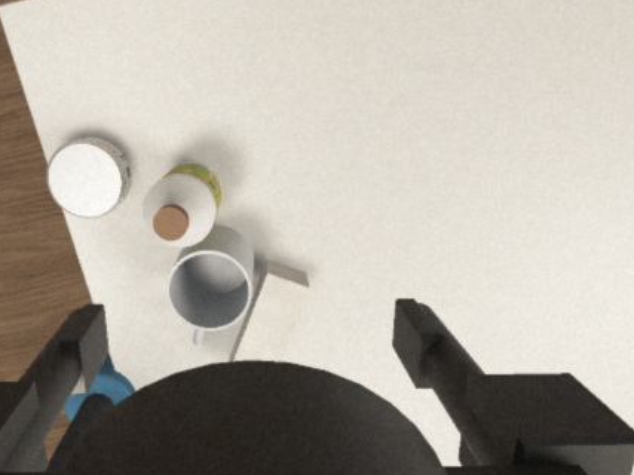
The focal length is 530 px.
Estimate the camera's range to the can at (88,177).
Approximately 0.53 m
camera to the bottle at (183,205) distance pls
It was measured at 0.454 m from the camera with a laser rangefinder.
0.454 m
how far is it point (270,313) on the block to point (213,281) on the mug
Approximately 0.085 m
